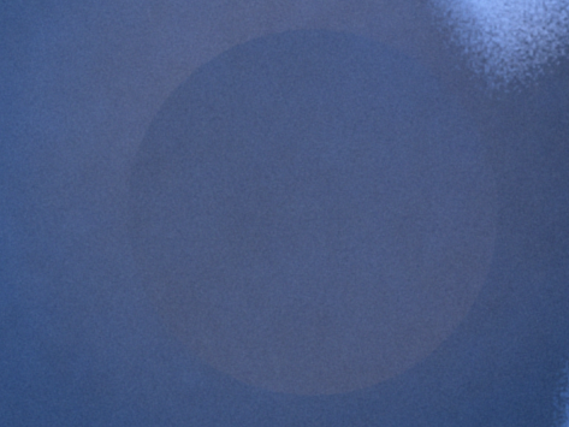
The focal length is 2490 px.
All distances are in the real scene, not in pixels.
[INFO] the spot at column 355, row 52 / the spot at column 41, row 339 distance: 8.7 centimetres
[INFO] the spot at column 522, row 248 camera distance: 49.7 centimetres
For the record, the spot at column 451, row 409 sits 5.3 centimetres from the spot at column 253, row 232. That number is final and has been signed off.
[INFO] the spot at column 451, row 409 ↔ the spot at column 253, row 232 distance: 5.3 centimetres
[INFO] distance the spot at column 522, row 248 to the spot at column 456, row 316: 1.9 centimetres
